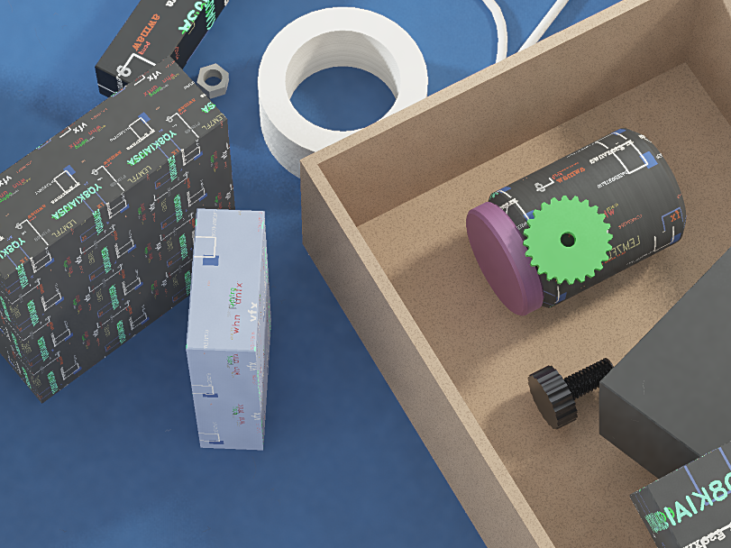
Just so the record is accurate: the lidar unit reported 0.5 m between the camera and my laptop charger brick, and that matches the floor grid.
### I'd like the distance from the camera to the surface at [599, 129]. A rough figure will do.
roughly 1.6 m

